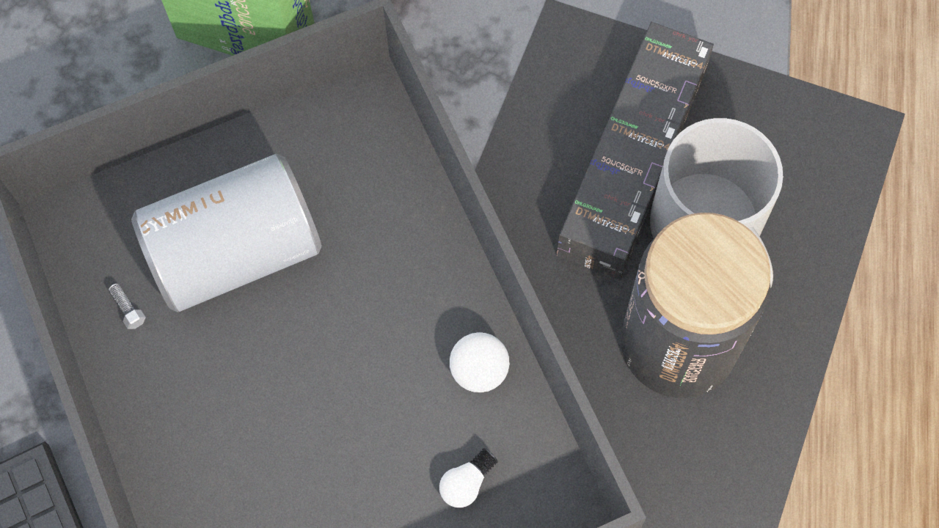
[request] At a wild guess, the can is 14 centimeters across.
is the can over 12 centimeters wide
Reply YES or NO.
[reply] NO
